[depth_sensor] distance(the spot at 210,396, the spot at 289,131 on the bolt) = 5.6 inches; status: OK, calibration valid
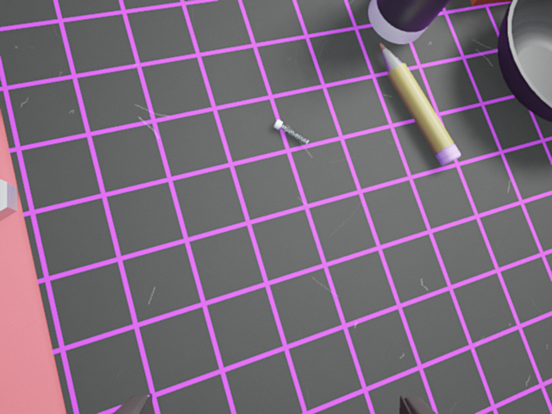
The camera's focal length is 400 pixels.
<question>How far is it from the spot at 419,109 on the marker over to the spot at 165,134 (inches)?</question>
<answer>5.7</answer>
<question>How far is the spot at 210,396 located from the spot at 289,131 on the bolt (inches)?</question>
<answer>5.6</answer>
